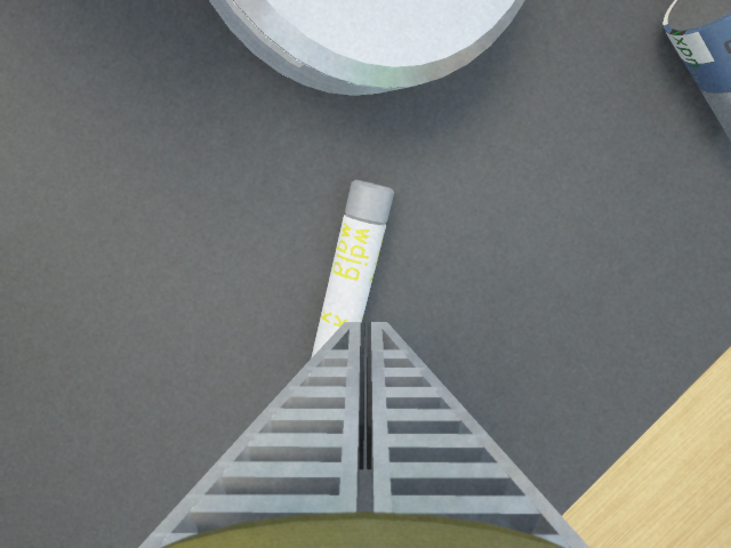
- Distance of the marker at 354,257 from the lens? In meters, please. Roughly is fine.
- 0.13 m.
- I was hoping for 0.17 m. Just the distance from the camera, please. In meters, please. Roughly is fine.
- 0.13 m.
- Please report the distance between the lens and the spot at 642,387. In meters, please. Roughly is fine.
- 0.22 m.
